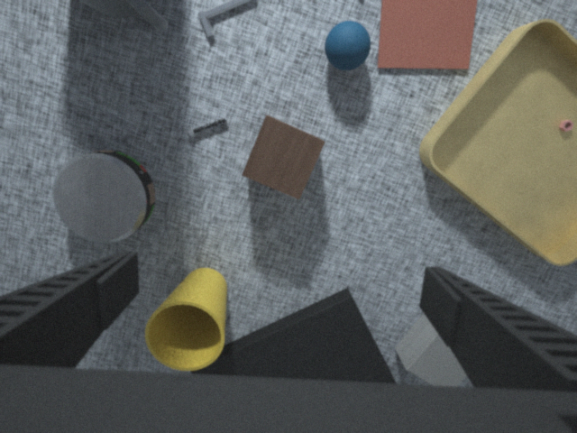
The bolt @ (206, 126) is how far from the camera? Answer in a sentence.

The bolt @ (206, 126) is at a depth of 359 mm.

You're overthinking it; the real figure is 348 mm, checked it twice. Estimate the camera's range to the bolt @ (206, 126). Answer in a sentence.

The bolt @ (206, 126) has a depth from the camera of 348 mm.

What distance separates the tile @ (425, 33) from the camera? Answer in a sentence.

Along the camera's viewing axis, the tile @ (425, 33) is 333 mm out.

